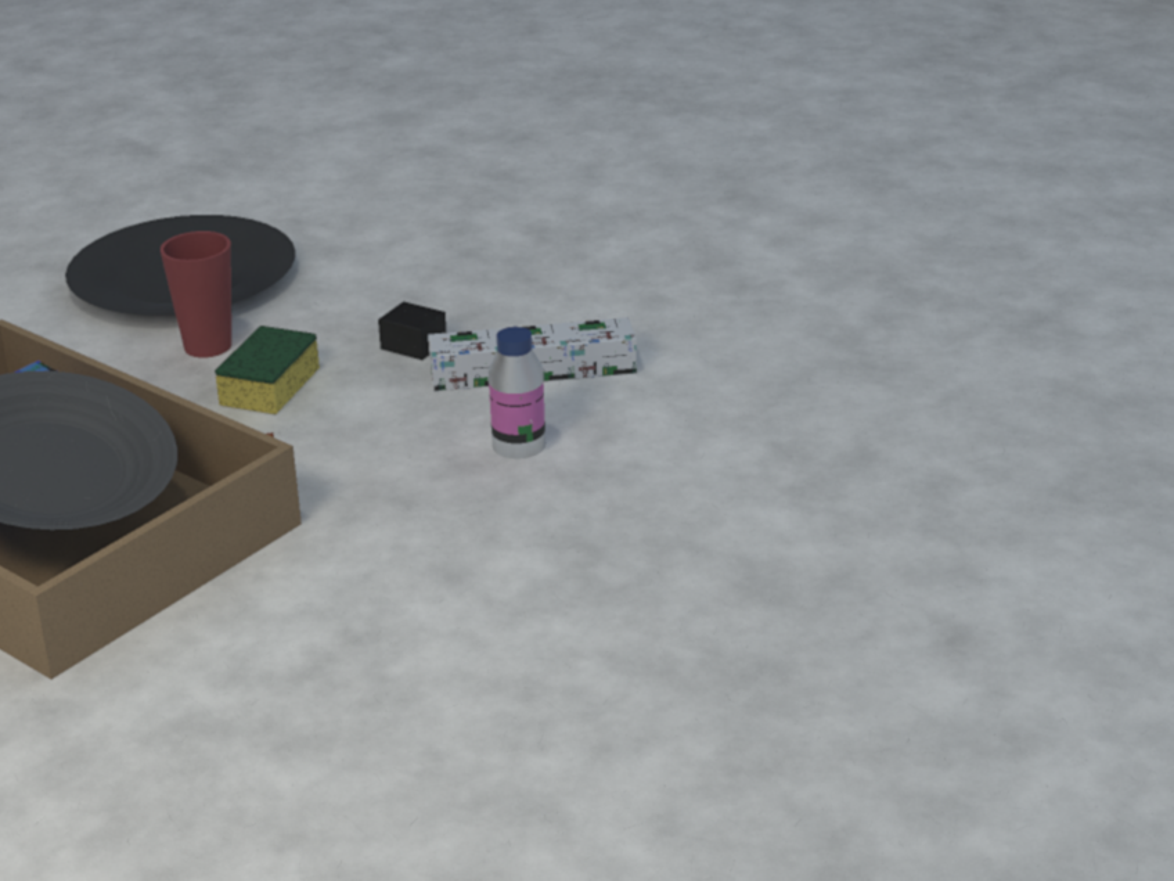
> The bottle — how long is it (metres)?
Approx. 0.11 metres.
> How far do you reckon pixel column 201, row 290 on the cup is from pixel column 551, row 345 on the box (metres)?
Approx. 0.33 metres.
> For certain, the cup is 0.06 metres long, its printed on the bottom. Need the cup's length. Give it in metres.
0.06 metres.
